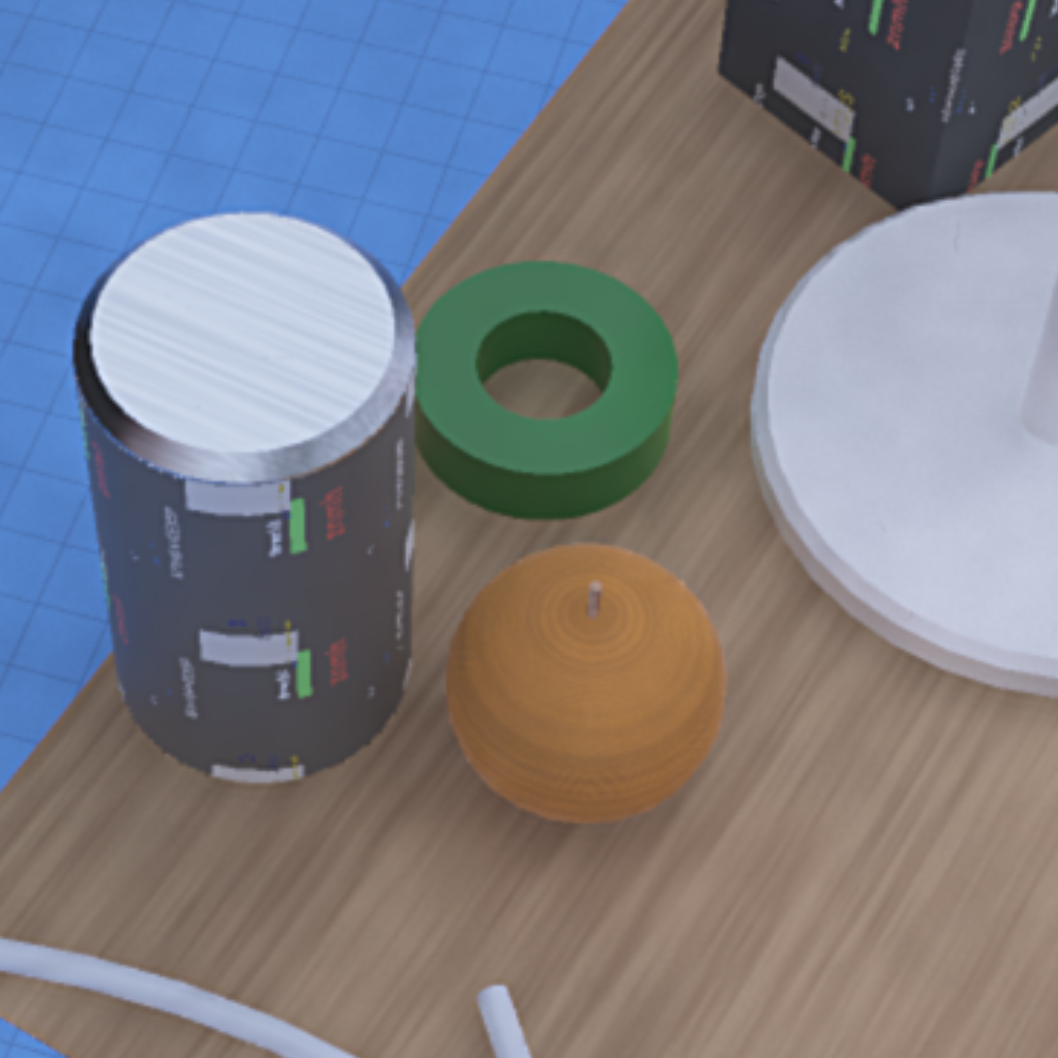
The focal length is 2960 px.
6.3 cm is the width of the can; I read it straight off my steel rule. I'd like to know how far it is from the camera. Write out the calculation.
True size ≈ 6.3 cm, as given
Endpoints: (94, 498), (413, 498)
Size in the image = 413 - 94 = 319 px
Distance = focal length * true size / size in the image = 2960 * 6.3 / 319 = 58.5 cm
